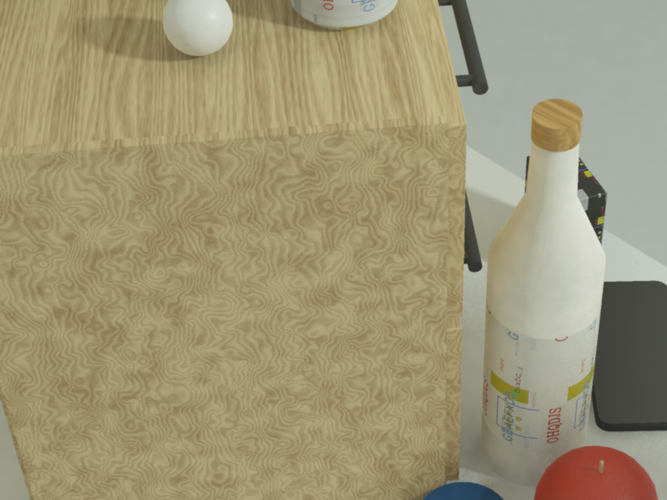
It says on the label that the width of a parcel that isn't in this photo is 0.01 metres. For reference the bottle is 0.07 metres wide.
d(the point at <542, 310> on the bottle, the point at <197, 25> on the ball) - 0.26 metres
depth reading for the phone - 1.04 metres
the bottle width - 0.07 metres
